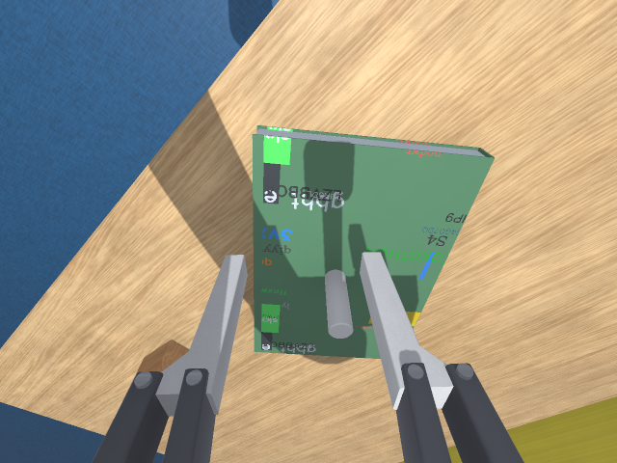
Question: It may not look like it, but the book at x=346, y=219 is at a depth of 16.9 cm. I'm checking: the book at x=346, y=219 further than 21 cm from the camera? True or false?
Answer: False.

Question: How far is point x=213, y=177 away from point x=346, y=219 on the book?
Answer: 8.1 cm.

